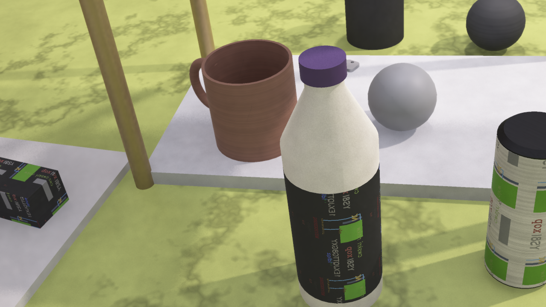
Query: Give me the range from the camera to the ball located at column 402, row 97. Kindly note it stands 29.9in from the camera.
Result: 29.9in.
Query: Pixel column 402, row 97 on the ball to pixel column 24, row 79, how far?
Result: 24.4in.
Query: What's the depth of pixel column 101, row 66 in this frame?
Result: 28in.
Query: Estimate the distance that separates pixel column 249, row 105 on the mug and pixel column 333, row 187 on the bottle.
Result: 9.5in.
